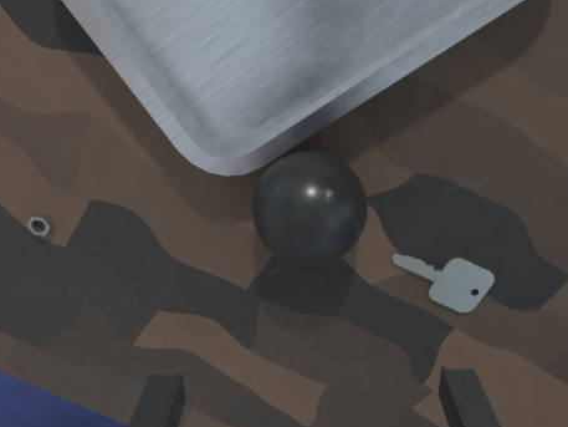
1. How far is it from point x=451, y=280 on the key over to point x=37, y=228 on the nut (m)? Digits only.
0.207
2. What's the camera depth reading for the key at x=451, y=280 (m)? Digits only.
0.248
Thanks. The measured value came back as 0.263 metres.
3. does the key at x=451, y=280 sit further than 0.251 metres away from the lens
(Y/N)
Y.
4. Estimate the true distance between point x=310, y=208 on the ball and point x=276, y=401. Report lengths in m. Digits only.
0.161
